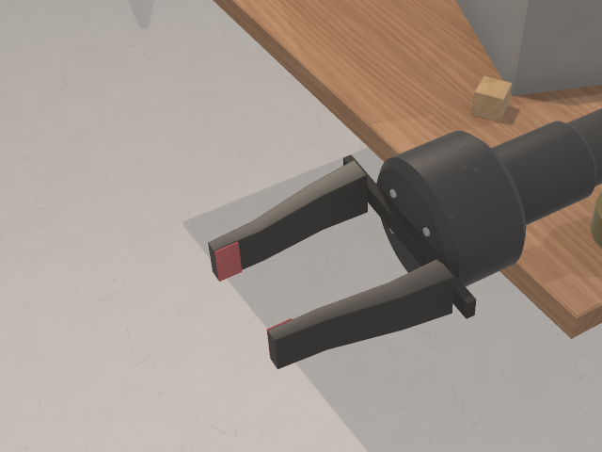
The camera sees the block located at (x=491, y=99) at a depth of 116 cm.
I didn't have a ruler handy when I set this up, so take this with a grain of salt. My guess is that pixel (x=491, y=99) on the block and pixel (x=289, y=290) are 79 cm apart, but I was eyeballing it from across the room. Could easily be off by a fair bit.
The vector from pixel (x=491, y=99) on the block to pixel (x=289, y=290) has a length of 77 cm.
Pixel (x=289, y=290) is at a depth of 187 cm.
